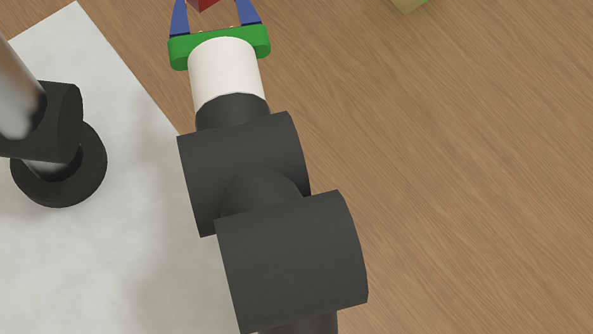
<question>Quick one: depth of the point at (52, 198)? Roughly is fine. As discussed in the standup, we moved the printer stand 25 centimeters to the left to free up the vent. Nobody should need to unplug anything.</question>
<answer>Around 95 centimeters.</answer>
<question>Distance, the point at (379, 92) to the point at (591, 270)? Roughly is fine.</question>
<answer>Straight line: 70 centimeters.</answer>
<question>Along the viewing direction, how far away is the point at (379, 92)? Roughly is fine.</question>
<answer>198 centimeters or so.</answer>
